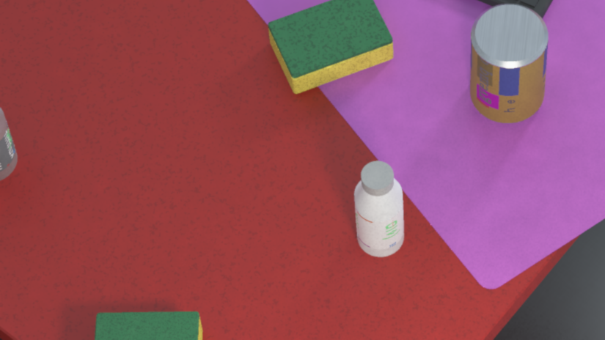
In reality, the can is 7cm wide.
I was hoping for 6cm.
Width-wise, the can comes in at 7cm.
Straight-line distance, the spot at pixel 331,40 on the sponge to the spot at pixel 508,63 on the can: 20cm.
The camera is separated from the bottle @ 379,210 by 203cm.
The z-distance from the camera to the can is 209cm.
